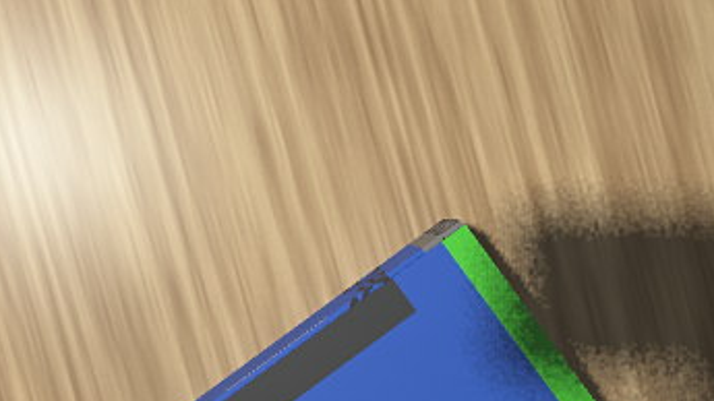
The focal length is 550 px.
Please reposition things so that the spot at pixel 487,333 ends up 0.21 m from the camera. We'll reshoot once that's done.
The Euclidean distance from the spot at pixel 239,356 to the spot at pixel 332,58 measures 0.06 m.
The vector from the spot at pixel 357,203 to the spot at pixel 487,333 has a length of 0.04 m.
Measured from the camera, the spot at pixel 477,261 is 0.1 m away.
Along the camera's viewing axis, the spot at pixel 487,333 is 0.1 m out.
